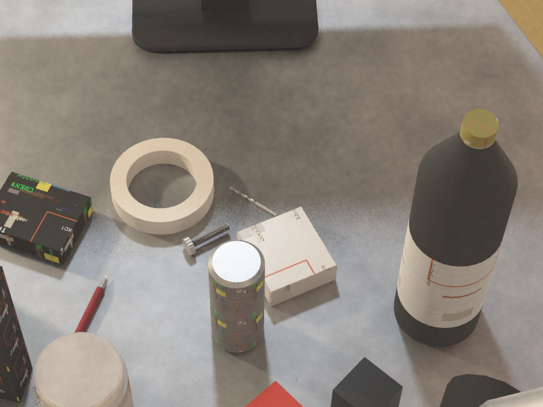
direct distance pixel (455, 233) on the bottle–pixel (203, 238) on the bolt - 13 inches.
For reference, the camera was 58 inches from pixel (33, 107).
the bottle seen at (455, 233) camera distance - 45 inches.
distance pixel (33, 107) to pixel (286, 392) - 18 inches.
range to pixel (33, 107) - 58 inches.
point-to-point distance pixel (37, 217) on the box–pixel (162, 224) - 5 inches.
